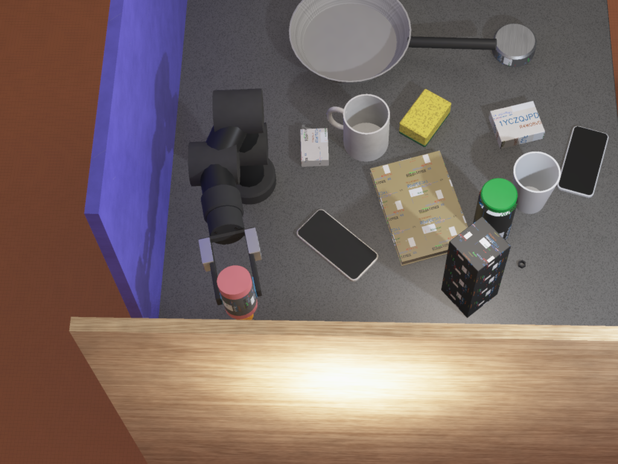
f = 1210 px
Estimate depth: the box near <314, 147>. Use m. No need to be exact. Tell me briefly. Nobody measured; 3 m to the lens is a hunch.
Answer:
About 2.3 m from the camera.
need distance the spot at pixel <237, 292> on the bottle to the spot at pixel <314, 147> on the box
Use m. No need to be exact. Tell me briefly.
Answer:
0.5 m or so.
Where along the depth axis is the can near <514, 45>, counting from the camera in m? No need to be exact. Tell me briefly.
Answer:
The can near <514, 45> sits about 2.4 m away.
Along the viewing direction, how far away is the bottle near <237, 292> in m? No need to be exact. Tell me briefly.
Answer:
Maybe 1.9 m.
